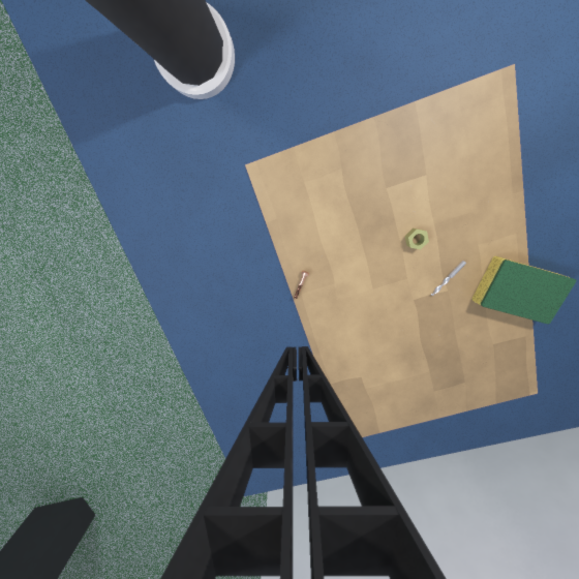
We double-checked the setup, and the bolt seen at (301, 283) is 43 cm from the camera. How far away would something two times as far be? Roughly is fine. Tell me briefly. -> Going by the figure you gave, it's 86 cm.
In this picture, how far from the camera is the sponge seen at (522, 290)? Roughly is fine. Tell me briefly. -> It's 41 cm away.
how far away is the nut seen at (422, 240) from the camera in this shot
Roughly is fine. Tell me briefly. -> The depth is 41 cm.
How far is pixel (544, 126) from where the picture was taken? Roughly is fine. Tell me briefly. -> The camera is 37 cm from pixel (544, 126).
